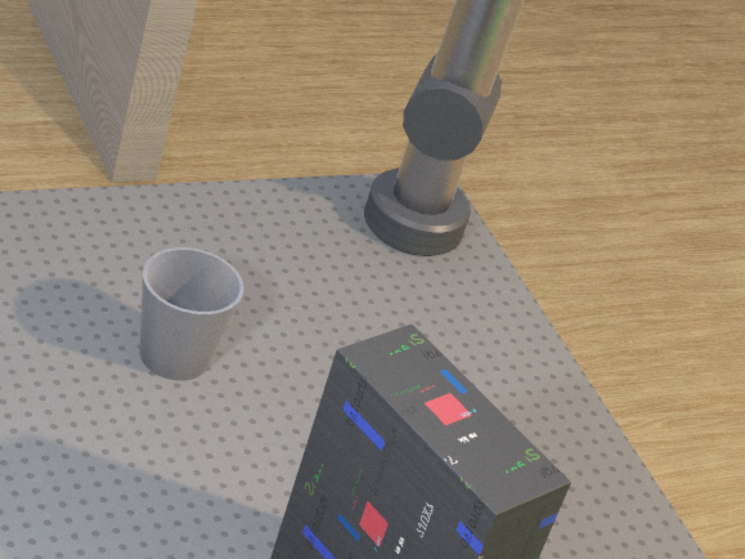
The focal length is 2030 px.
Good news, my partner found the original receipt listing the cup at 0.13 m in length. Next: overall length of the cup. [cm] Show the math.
Physical size = 13.0 cm (from the question)
So the length is 13.0 cm.
